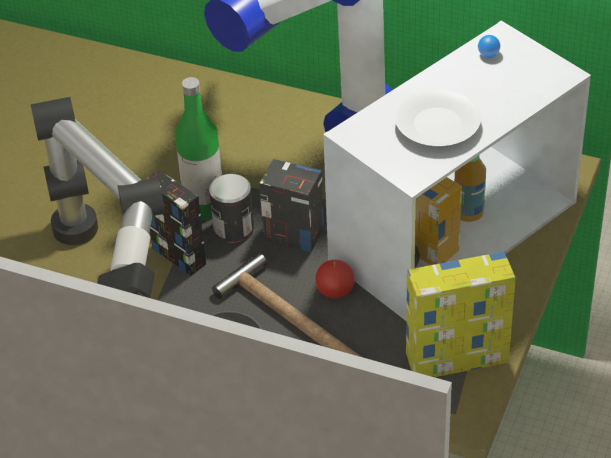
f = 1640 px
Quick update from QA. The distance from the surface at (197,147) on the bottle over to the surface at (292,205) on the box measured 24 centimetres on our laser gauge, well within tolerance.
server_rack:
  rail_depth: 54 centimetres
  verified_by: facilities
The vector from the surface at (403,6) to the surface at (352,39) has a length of 30 centimetres.
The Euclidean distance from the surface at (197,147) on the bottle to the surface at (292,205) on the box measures 24 centimetres.
